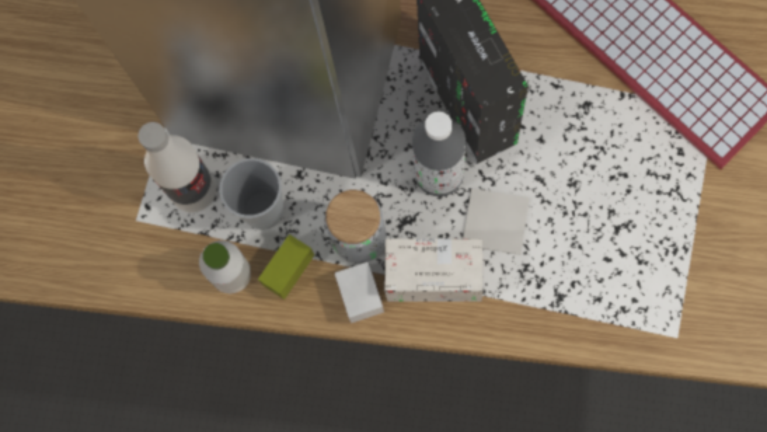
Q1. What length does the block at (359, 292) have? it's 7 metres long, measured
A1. I think there's been a mix-up: it looks like 0.06 metres, not 7 metres.

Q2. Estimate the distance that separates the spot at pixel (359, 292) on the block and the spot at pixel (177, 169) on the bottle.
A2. about 0.27 metres

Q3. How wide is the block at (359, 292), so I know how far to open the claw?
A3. about 0.04 metres

